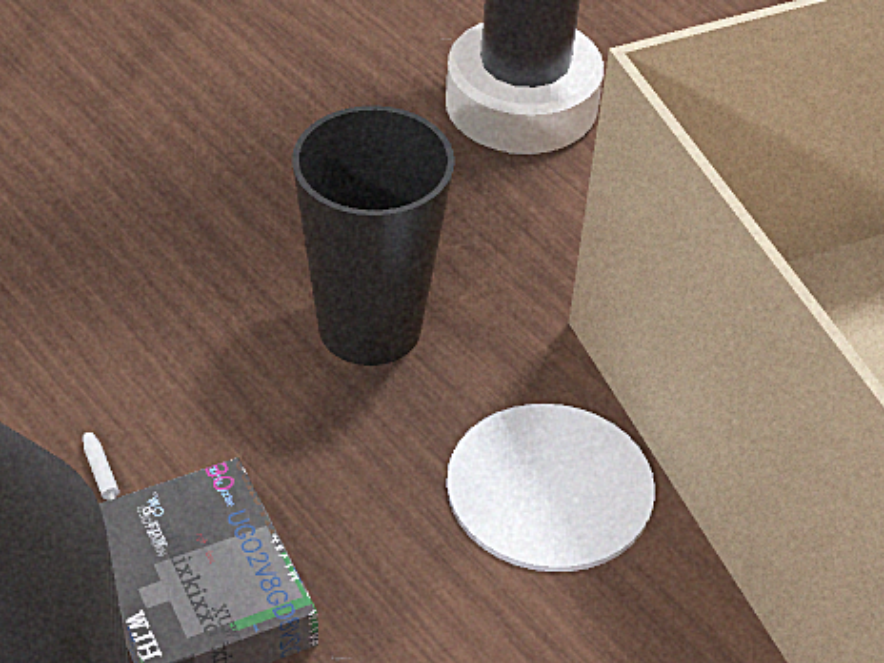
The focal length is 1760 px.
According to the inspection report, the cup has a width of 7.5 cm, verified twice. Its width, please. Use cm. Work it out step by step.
Real span: about 7.5 cm, as given
So the width is 7.5 cm.
